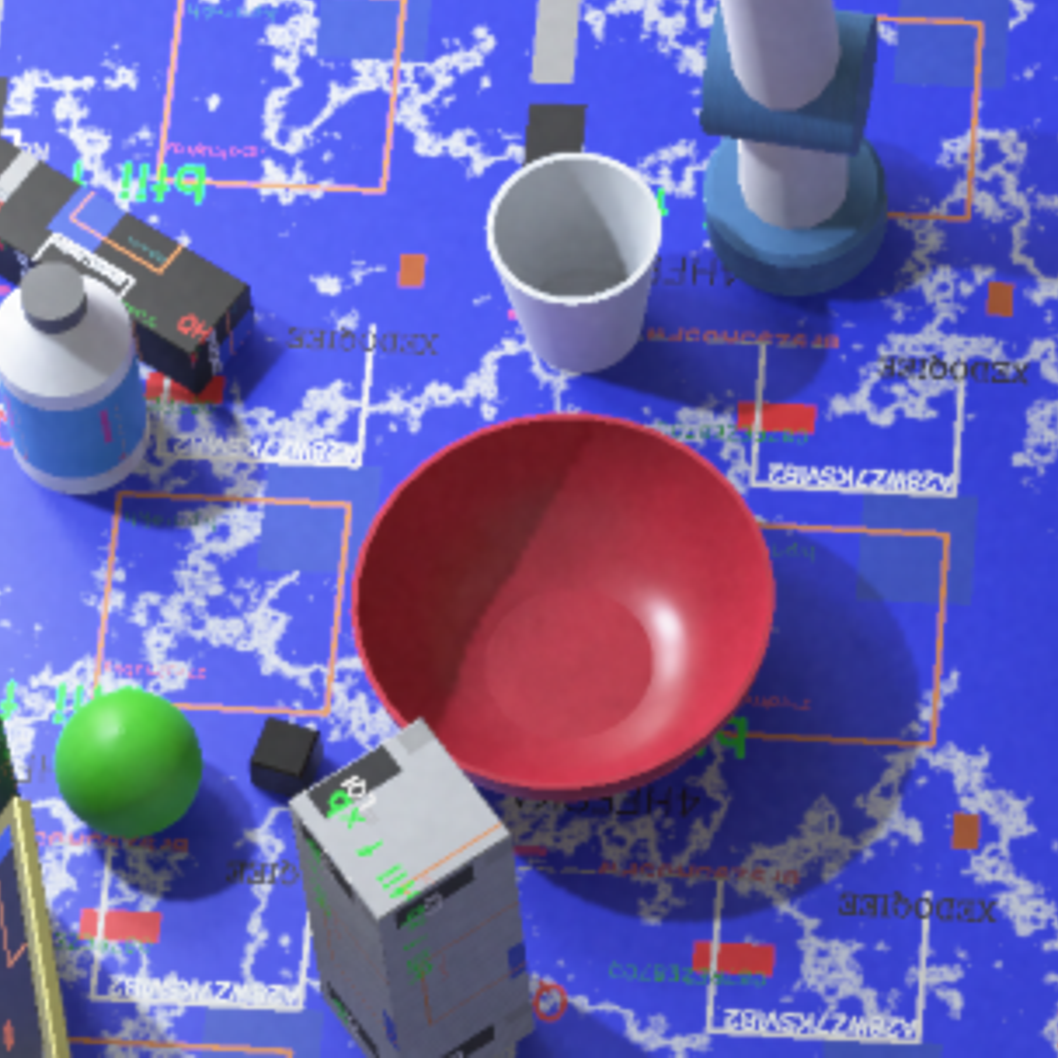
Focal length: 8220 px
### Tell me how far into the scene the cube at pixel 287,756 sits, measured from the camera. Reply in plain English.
The distance between the lens and the cube at pixel 287,756 is 3.7 m.

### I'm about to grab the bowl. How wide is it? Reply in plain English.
The bowl has a width of 0.19 m.

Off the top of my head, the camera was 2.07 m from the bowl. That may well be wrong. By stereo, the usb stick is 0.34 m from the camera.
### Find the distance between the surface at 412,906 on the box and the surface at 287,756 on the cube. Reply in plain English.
Straight-line distance, the surface at 412,906 on the box to the surface at 287,756 on the cube: 0.24 m.

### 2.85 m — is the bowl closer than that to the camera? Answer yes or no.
no

